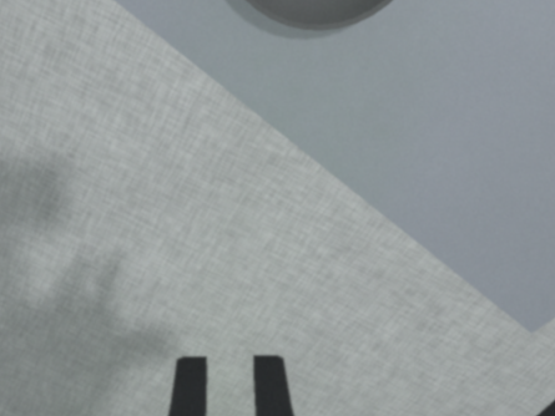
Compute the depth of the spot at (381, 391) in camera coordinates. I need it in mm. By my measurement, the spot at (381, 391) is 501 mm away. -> According to the information above, 501 mm.
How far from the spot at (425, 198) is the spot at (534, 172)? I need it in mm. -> Straight line: 62 mm.
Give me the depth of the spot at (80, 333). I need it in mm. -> The camera is 494 mm from the spot at (80, 333).
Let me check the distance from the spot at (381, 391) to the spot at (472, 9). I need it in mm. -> 277 mm
